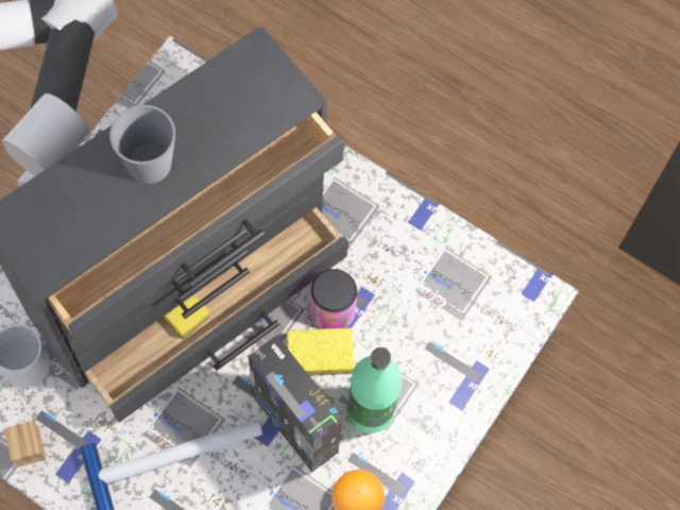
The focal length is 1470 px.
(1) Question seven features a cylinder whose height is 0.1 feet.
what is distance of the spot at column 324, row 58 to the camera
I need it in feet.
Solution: 12 feet
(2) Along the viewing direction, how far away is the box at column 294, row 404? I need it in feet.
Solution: 7 feet
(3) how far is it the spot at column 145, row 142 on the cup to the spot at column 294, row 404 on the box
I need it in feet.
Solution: 1.4 feet
